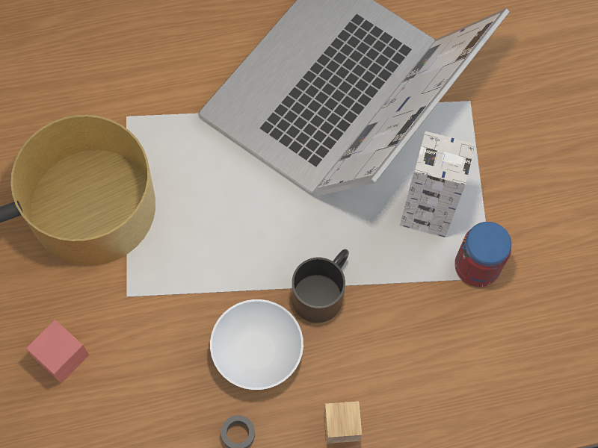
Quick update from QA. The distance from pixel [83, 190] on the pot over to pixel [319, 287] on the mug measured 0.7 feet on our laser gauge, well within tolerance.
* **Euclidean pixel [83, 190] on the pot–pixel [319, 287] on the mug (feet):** 0.7
